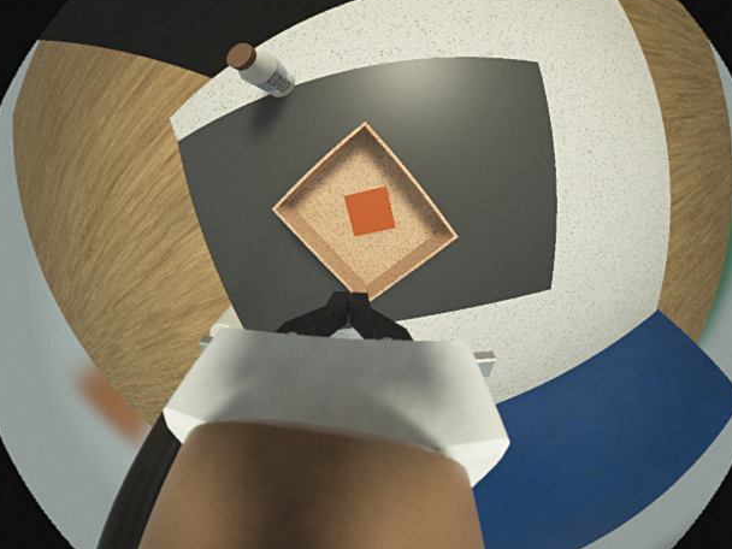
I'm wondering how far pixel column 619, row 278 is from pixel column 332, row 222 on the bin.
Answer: 64.7 centimeters
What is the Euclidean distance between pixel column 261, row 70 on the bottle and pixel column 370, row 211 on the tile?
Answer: 23.8 centimeters
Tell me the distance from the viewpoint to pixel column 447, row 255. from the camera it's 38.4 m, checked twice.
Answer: 38.4 m can't be right. It looks like about 38.4 centimeters.
